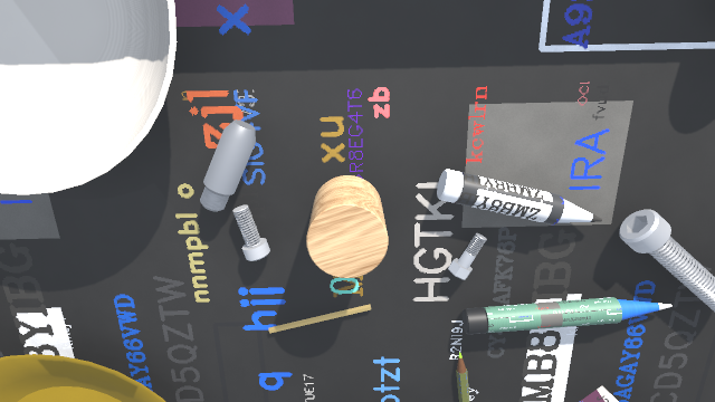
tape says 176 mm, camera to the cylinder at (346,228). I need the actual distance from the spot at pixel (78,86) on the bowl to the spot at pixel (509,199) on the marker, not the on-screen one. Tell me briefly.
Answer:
186 mm
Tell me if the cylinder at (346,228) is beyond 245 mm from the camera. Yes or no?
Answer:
No.
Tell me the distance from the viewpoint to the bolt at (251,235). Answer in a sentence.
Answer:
That's 209 mm.
